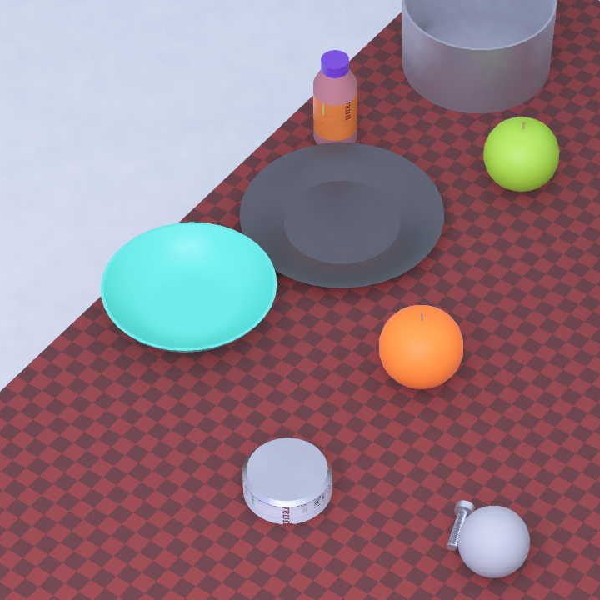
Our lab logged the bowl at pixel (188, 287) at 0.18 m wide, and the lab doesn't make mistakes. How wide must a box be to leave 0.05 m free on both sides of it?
0.28 m
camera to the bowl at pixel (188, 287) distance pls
2.7 m
